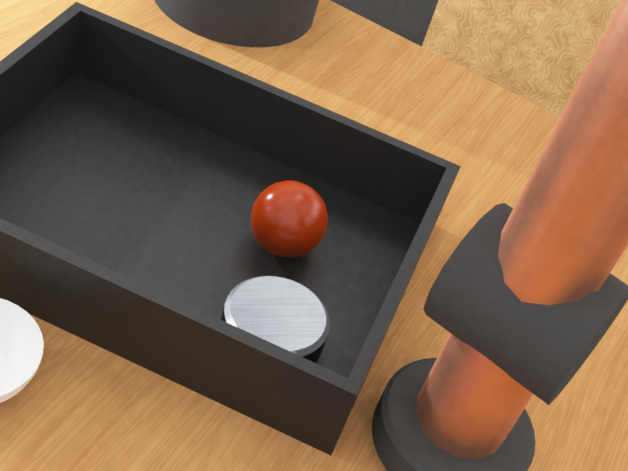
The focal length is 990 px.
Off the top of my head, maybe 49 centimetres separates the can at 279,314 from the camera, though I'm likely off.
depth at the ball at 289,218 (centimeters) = 83
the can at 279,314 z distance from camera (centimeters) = 78
